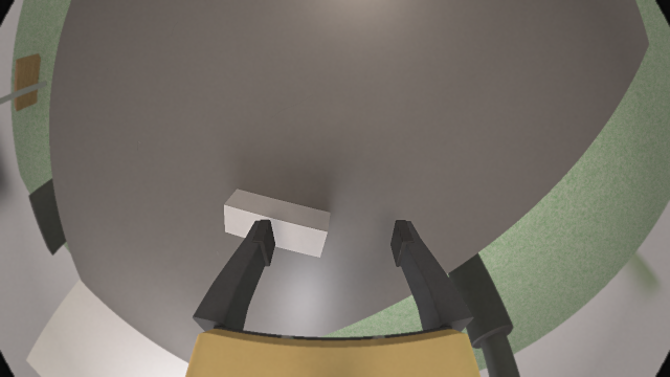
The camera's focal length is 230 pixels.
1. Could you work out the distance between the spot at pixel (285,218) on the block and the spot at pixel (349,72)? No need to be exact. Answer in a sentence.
The 3D distance between the spot at pixel (285,218) on the block and the spot at pixel (349,72) comes to 12cm.
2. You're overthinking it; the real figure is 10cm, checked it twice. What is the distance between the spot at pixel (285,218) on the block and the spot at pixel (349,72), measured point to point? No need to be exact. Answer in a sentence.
A straight line from the spot at pixel (285,218) on the block to the spot at pixel (349,72) would be 10cm long.
